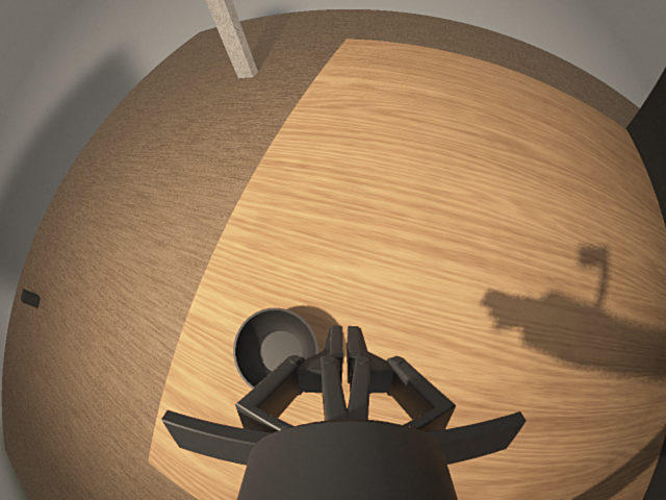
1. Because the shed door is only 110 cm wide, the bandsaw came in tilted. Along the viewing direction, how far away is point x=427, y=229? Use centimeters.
33.9
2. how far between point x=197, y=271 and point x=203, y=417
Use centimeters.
123.1
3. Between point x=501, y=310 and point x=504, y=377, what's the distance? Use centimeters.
8.8
